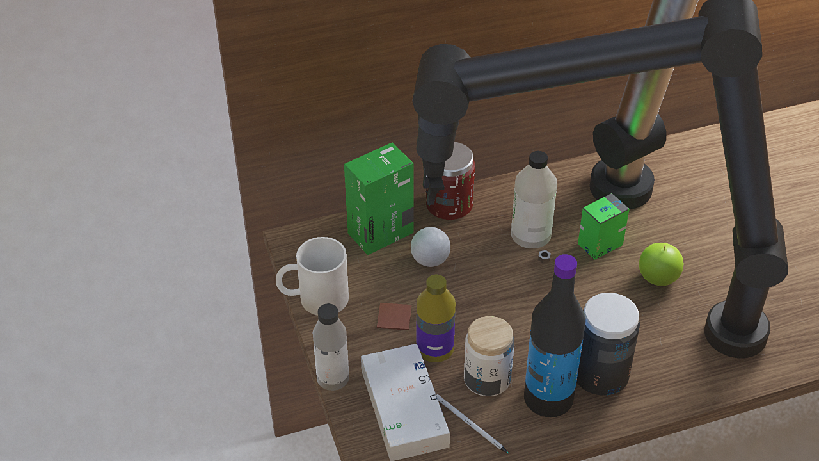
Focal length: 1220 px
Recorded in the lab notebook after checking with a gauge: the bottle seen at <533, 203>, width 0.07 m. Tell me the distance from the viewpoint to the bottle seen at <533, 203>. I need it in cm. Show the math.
True size = 7.0 cm (from the question)
Opposite edges: (514, 197), (555, 201)
Apparent size = √((555 - 514)² + (201 - 197)²) = 41 px
Depth = focal length · true size / apparent size = 1220 · 7.0 / 41 = 208.3 cm
